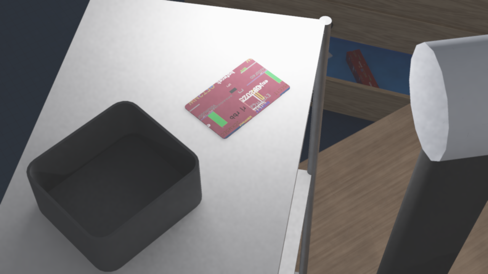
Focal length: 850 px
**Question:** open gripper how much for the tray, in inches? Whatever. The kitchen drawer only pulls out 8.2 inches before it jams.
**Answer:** 4.7

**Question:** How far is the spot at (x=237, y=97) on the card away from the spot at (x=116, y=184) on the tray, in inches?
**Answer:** 5.5

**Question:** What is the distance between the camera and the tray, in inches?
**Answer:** 28.1

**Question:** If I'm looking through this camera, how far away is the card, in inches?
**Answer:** 30.5

